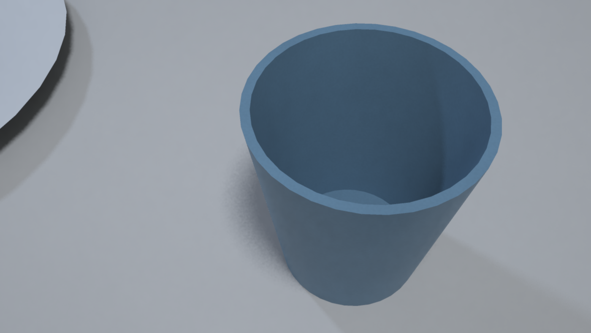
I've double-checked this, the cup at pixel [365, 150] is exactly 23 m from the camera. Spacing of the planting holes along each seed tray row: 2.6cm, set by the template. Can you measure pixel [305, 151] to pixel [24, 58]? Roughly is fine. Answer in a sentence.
It comes to 15cm.
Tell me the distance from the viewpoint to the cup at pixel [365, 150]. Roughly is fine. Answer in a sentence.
23 m can't be right. It looks like about 23cm.
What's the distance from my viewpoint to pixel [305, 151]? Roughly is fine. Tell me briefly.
Maybe 22cm.
